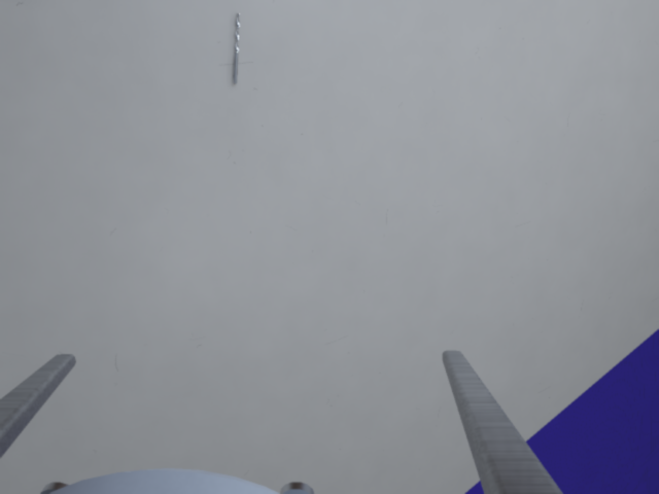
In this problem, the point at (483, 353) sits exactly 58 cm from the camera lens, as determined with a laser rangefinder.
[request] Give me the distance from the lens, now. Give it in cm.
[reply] 58 cm
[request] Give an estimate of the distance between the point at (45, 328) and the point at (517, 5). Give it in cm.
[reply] approx. 50.2 cm
